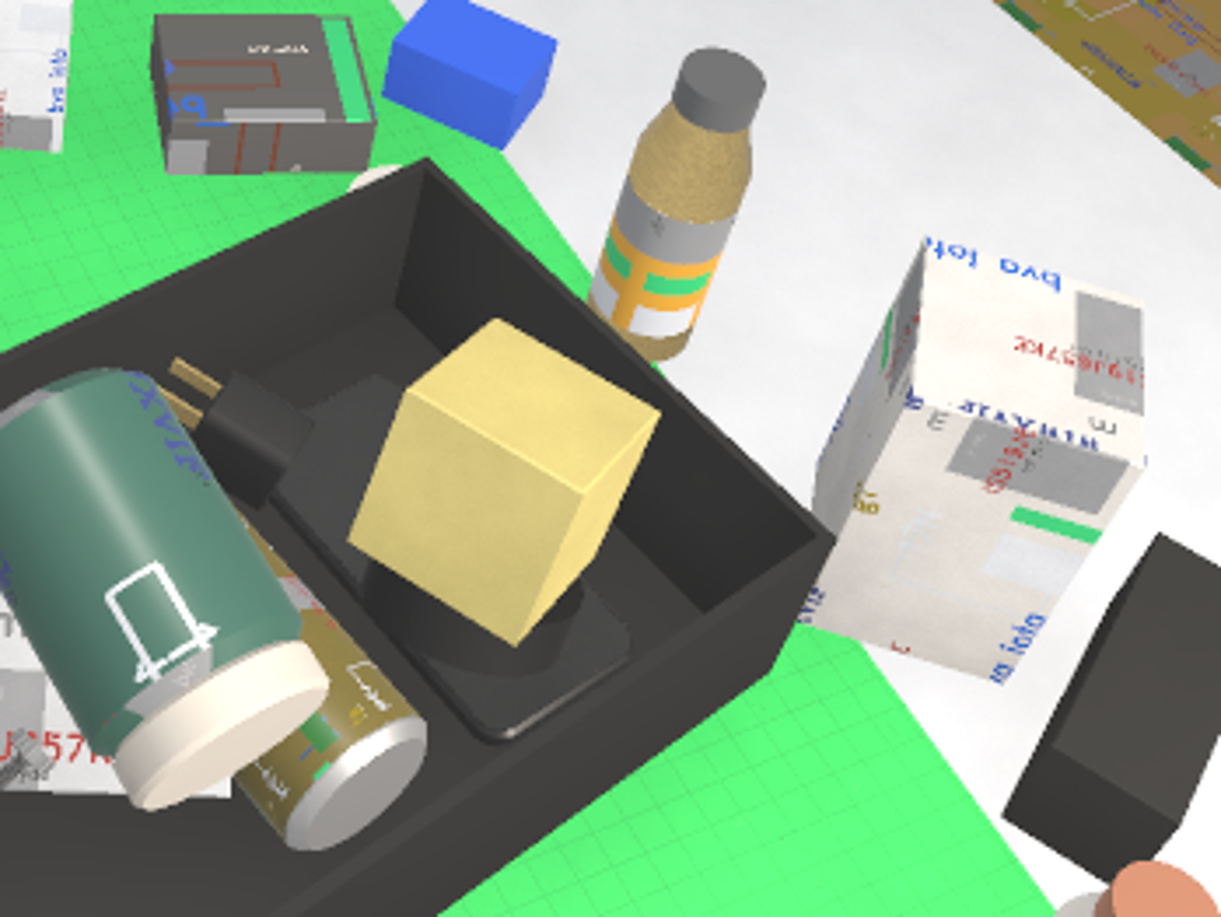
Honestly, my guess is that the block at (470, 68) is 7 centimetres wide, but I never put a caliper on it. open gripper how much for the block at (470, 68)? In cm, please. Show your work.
Depth ≈ 85.0 cm
Opposite edges: (398, 37), (536, 98)
Size in the image = √((536 − 398)² + (98 − 37)²) = 151 px
Focal length ≈ 2070 px
True size = depth × size in the image ÷ focal length = 85.0 × 151 ÷ 2070 = 6.2 cm
